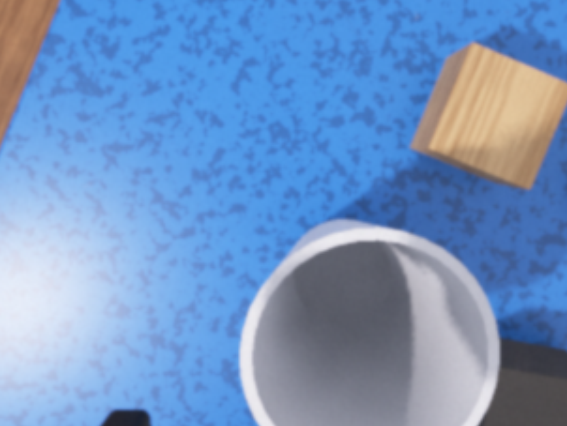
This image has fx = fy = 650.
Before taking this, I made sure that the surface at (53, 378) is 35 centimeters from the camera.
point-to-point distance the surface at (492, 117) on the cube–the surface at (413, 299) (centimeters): 8.9
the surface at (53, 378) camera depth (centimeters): 35
